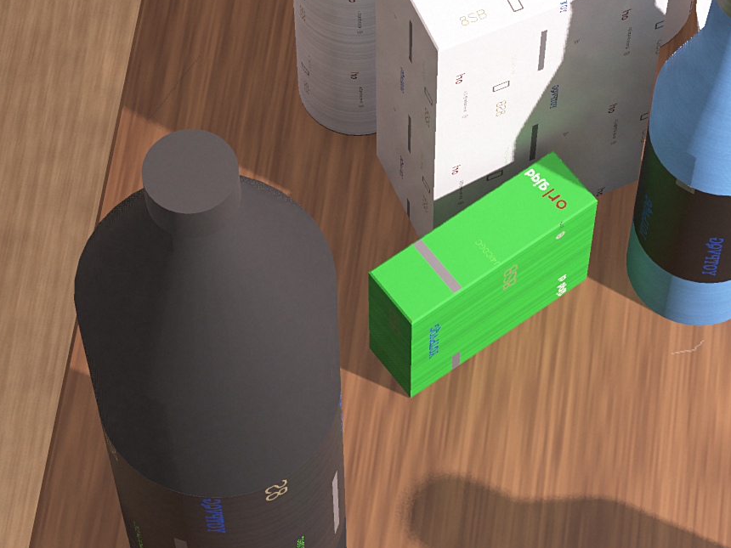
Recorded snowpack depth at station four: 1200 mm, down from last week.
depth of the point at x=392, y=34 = 1074 mm
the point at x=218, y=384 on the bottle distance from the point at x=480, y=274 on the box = 230 mm
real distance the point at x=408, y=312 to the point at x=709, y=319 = 148 mm
